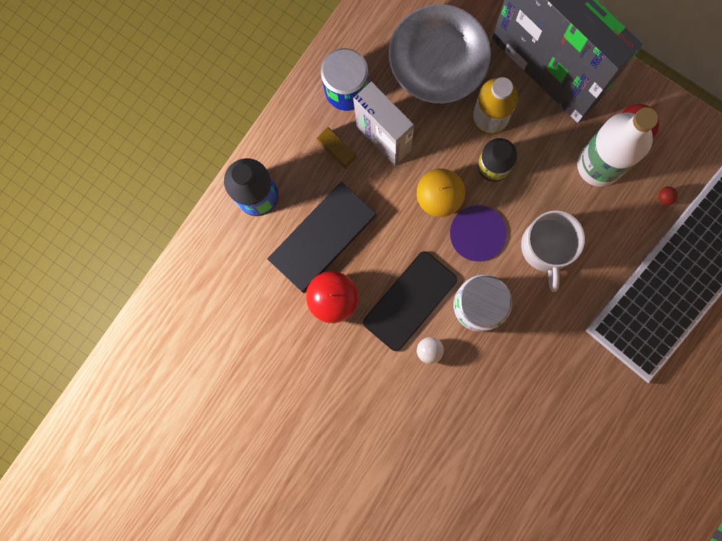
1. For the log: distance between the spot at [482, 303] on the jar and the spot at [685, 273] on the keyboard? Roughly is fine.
35 cm
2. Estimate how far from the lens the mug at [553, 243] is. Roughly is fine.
164 cm
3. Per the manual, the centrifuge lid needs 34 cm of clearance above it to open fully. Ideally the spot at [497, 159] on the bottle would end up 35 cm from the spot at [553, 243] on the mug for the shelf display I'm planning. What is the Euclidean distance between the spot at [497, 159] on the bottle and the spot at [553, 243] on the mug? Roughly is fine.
19 cm
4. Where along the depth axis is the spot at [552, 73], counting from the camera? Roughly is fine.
158 cm
